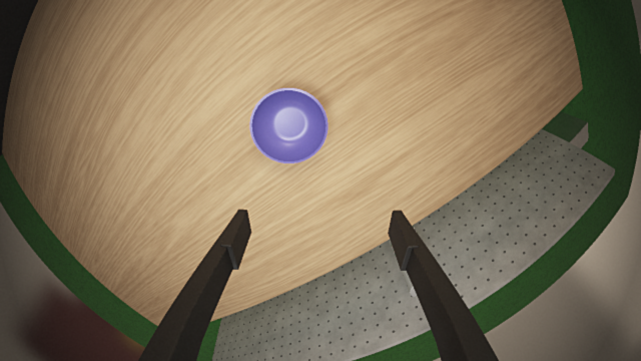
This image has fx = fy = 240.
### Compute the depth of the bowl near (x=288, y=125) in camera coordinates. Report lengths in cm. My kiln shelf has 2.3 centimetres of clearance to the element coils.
33.7 centimetres

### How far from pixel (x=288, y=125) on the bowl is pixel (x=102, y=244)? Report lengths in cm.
61 centimetres

